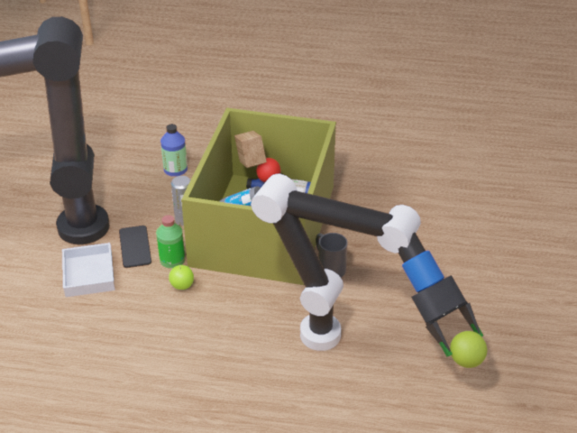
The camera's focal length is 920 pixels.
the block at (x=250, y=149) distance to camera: 2.4 m
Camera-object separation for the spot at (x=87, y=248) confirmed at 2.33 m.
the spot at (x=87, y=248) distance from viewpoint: 2.33 m
